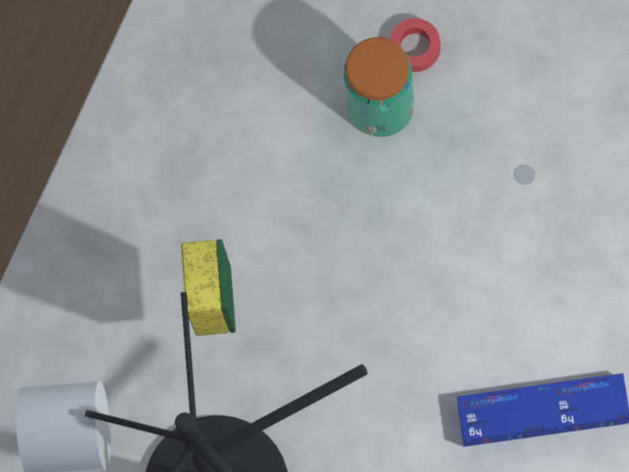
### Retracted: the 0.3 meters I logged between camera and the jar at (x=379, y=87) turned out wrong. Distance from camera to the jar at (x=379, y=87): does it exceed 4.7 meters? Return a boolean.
false

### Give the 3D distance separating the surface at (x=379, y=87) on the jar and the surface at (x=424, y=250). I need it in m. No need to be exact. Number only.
0.2

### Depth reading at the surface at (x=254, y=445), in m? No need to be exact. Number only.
3

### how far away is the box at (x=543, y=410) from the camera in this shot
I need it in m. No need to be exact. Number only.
3

